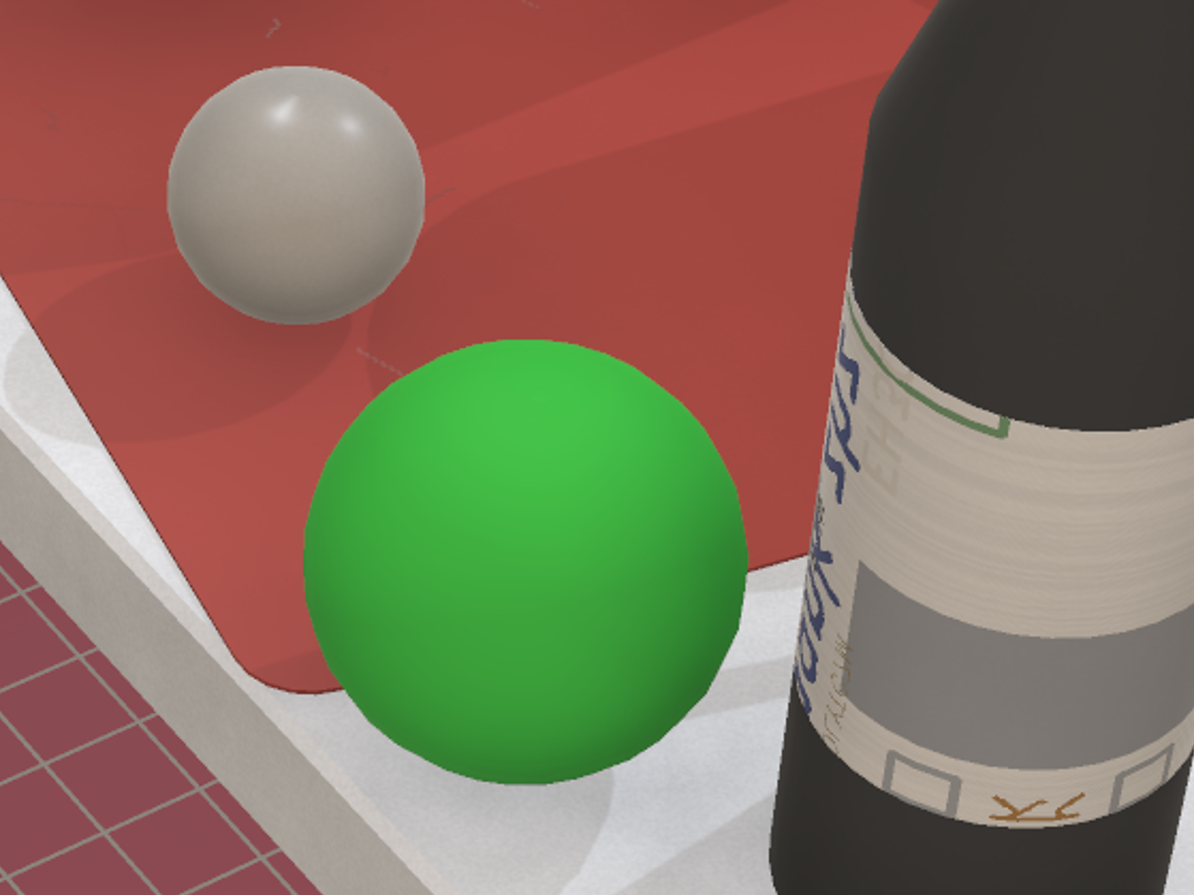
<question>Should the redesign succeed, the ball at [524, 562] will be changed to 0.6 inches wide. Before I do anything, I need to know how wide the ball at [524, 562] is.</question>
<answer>Approximately 2.6 inches.</answer>
